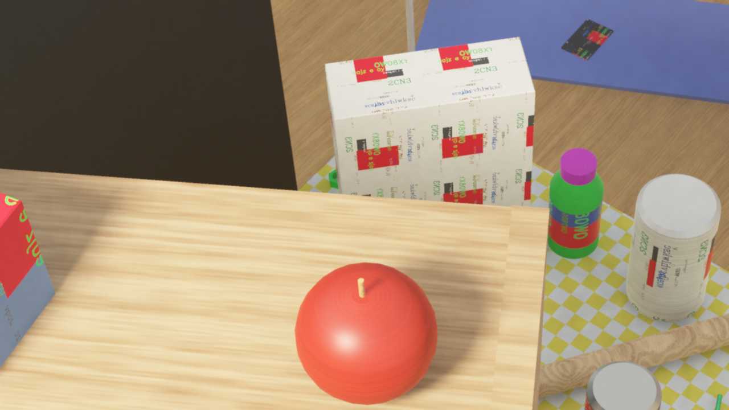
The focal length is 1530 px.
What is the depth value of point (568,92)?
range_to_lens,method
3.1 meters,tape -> 3.1 meters
